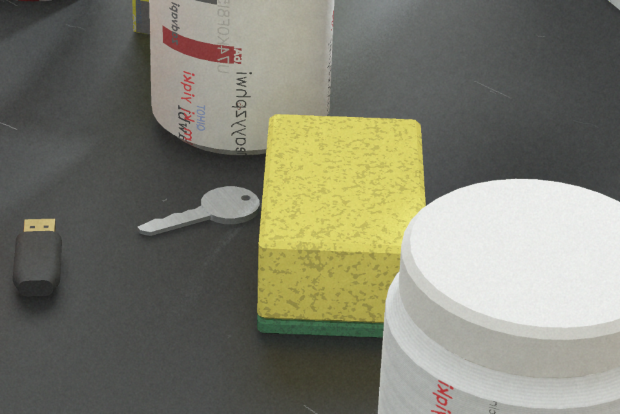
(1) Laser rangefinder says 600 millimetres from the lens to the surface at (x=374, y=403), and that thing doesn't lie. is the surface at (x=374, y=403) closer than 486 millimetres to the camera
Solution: no
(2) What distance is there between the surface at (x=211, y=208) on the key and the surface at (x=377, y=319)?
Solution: about 102 millimetres
